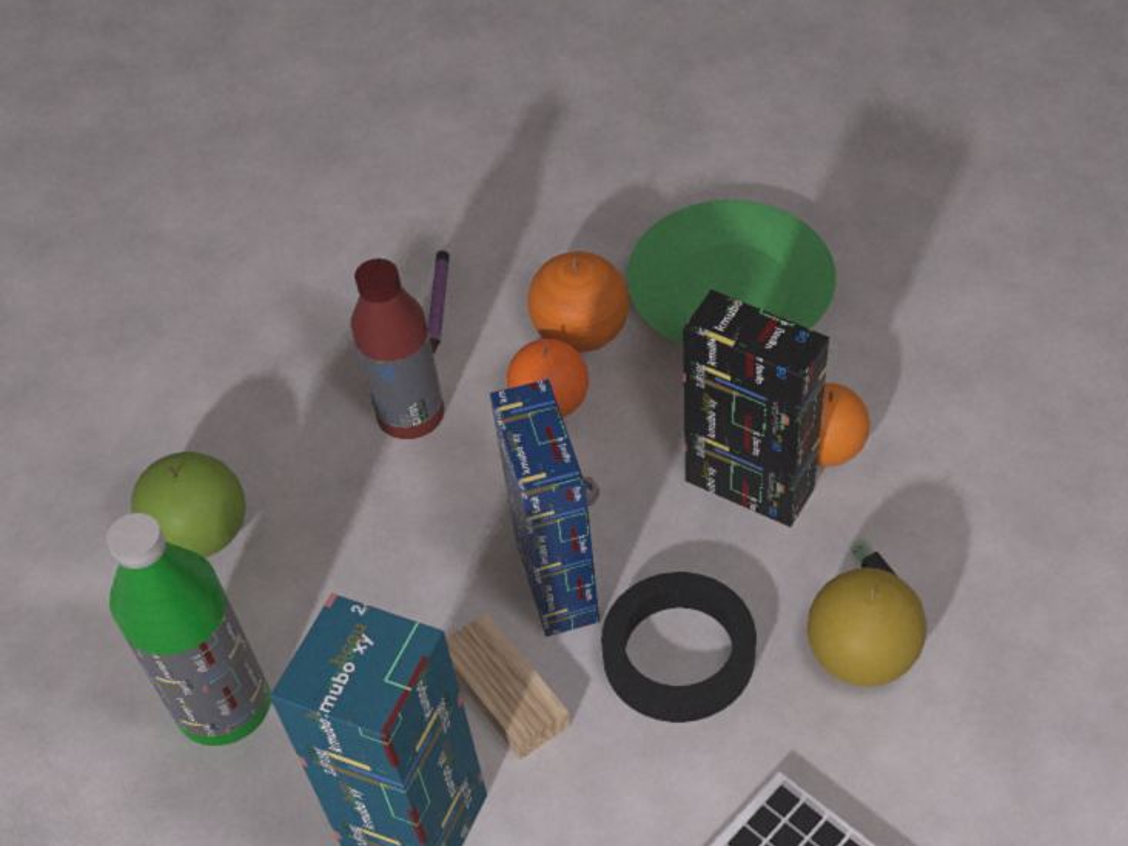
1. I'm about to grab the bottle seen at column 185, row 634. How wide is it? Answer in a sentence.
The bottle seen at column 185, row 634 measures 6.2 centimeters across.
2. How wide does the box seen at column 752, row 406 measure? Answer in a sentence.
The box seen at column 752, row 406 measures 9.7 centimeters across.
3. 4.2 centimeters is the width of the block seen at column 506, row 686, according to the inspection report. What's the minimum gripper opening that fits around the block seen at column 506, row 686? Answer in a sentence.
Measured across, the block seen at column 506, row 686 comes to 4.2 centimeters.
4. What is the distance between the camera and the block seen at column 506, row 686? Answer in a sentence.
The block seen at column 506, row 686 is at a depth of 102 centimeters.
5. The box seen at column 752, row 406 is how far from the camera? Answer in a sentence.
The distance from the camera to the box seen at column 752, row 406 is 102.8 centimeters.
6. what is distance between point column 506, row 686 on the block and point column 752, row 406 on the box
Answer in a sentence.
Between point column 506, row 686 on the block and point column 752, row 406 on the box, the distance is 23.9 centimeters.
